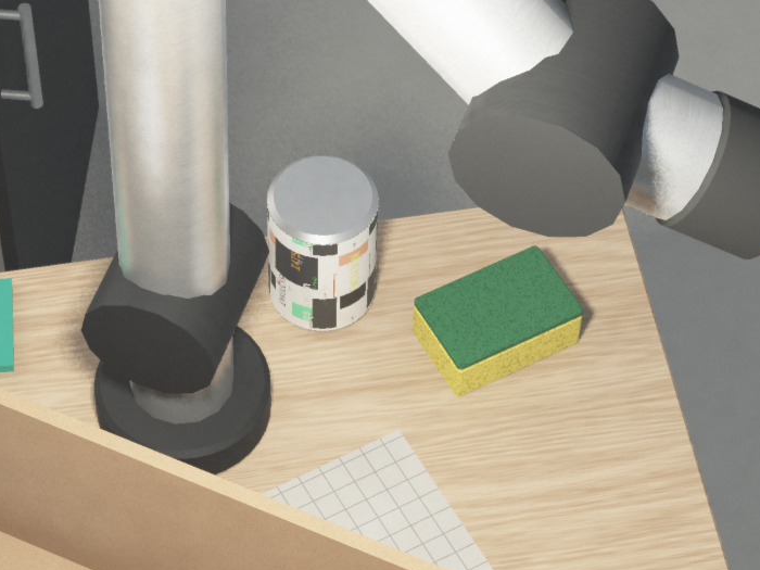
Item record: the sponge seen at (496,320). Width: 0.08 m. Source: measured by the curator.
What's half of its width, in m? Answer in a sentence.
That comes to 0.04 m.
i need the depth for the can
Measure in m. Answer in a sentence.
That's 1.94 m.
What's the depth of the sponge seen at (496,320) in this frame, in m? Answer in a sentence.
It's 1.99 m away.
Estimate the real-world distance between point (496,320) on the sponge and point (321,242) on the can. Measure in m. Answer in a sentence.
It comes to 0.15 m.
